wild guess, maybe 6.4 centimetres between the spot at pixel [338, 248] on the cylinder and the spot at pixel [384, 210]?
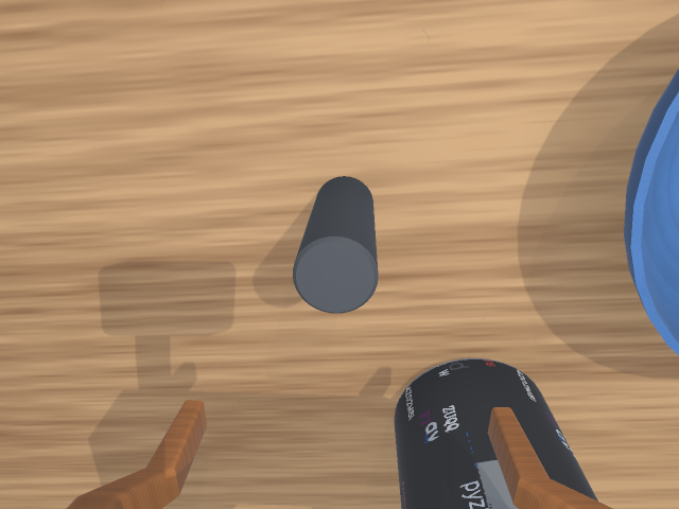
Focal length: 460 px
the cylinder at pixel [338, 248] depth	12.3 centimetres
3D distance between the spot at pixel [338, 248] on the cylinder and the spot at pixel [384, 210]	7.2 centimetres
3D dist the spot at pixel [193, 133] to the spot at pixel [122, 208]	4.7 centimetres
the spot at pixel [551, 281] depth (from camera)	20 centimetres
